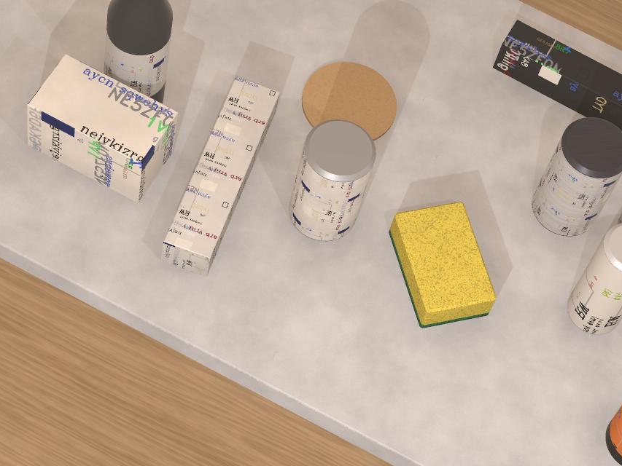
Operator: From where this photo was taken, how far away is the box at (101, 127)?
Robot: 1.65 metres
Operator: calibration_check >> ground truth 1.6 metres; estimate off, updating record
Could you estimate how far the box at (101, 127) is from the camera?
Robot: 1.6 metres
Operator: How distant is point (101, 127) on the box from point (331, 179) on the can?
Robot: 0.21 metres
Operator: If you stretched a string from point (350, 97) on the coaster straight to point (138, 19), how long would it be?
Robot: 0.26 metres
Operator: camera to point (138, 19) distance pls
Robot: 1.56 metres
